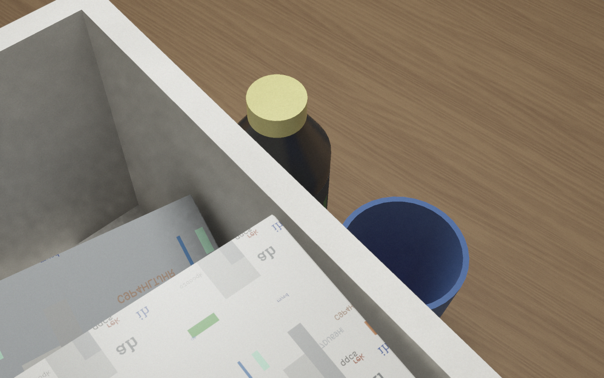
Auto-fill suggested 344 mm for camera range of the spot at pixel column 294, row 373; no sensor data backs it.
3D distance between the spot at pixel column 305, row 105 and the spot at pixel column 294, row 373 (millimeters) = 151
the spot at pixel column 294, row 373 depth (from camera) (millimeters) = 261
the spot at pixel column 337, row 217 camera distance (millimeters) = 499
